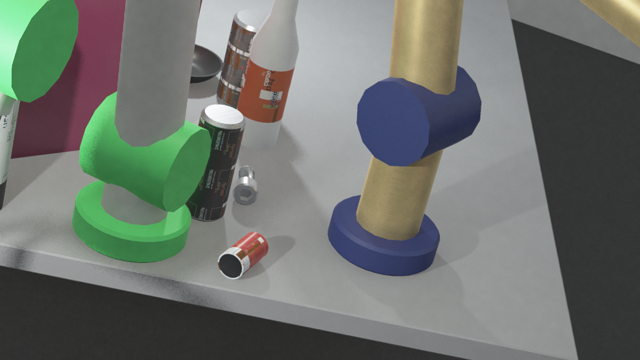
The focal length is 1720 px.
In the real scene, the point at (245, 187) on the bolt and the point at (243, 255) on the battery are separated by 0.16 metres, point to point.
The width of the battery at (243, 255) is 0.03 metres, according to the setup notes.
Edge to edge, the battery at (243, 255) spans 0.03 metres.
